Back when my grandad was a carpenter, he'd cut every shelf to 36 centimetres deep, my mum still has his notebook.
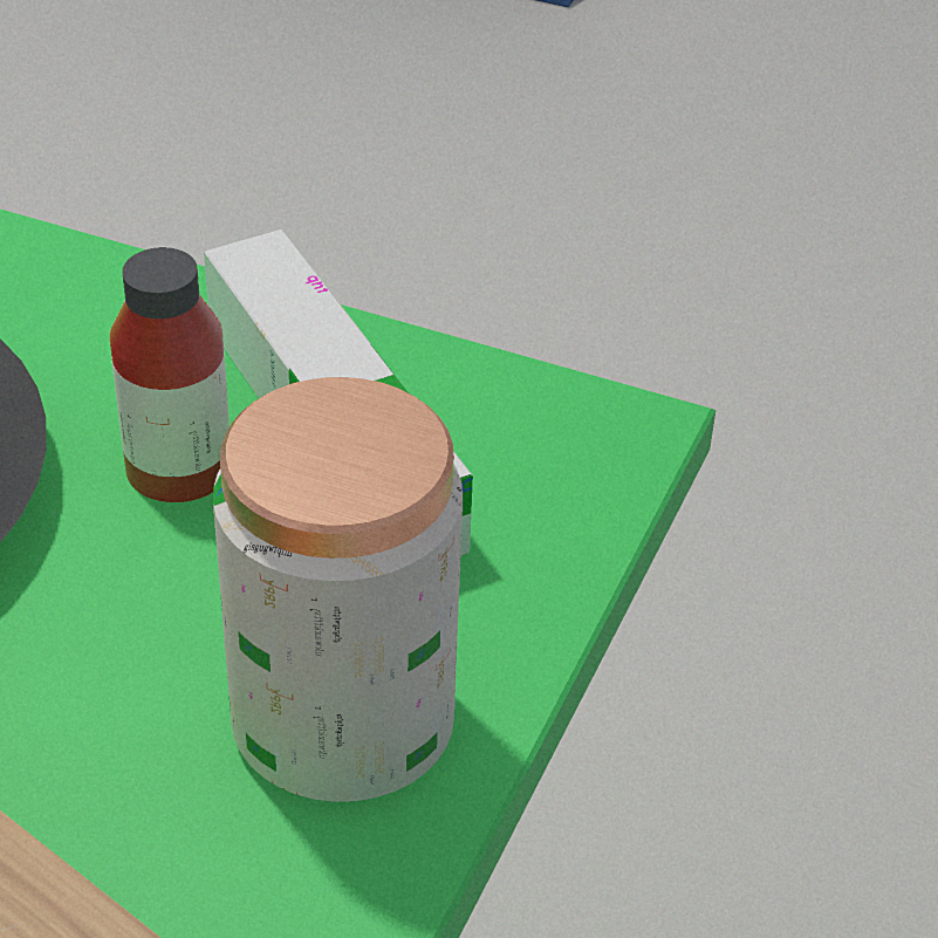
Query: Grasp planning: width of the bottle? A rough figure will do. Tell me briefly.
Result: Looks like 5 centimetres.
